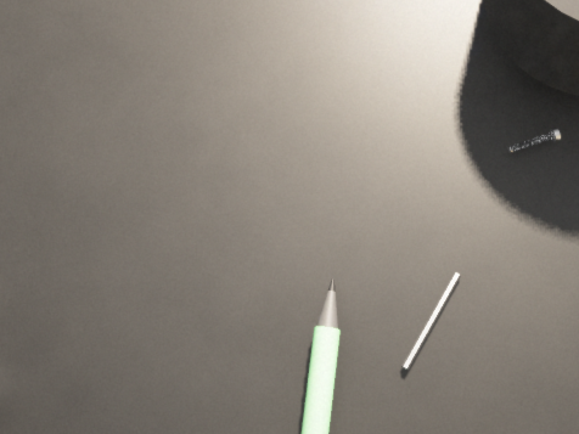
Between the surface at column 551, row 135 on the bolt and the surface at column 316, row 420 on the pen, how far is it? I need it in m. 0.152 meters
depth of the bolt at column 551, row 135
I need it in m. 0.288 meters
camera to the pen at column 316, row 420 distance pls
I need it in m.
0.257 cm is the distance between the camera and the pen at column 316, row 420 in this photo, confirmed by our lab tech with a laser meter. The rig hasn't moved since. That 0.257 cm doesn't fit this picture. I'd estimate 0.257 meters.
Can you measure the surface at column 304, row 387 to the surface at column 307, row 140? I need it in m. 0.107 meters
